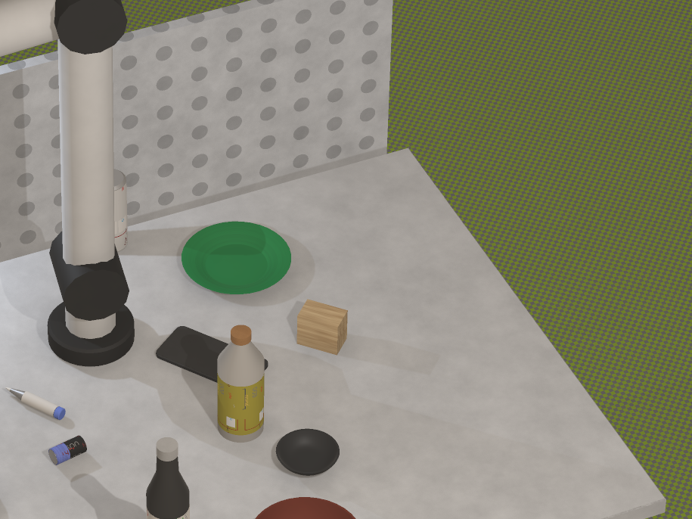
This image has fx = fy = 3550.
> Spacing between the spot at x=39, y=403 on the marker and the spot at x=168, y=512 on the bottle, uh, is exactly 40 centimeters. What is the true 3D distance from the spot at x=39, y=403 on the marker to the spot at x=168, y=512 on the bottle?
I get 40 centimeters.
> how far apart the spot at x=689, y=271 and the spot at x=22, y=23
228 centimeters
